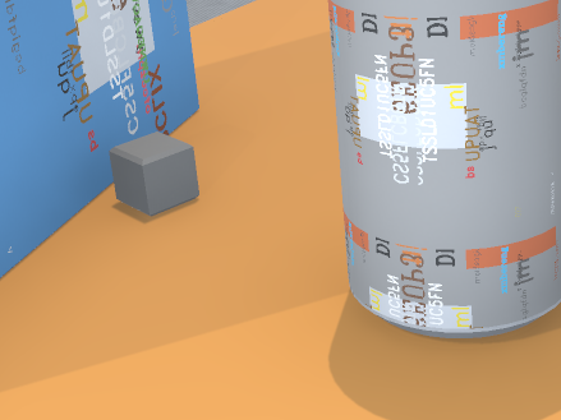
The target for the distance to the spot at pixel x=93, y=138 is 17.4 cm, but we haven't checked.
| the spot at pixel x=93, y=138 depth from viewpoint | 33.9 cm. |
